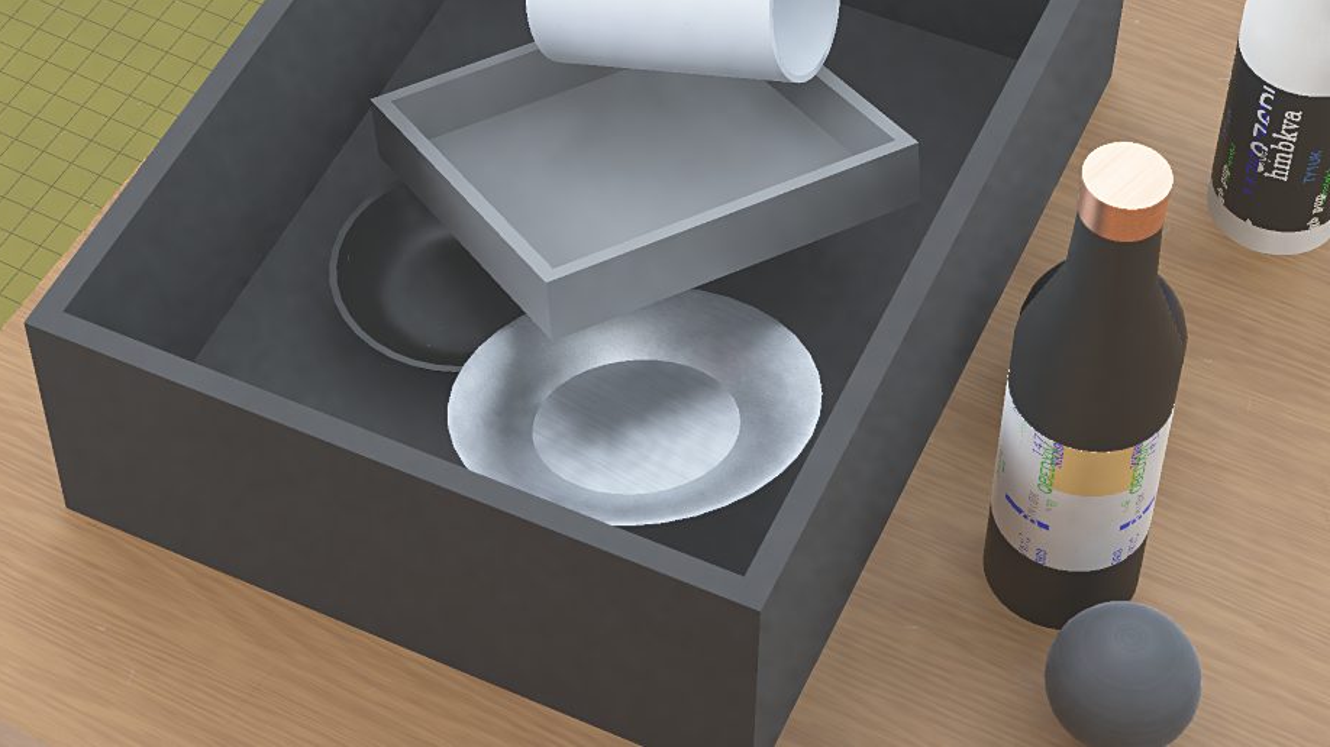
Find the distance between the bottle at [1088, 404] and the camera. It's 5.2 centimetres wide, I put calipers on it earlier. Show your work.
Real span = 5.2 cm (your figure)
Endpoints: (1008, 369), (1174, 402)
Span in the image = √((1174 − 1008)² + (402 − 369)²) = 169 px
Focal length ≈ 3200 px
Depth = focal length × real span ÷ span in the image = 3200 × 5.2 ÷ 169 = 98.5 cm
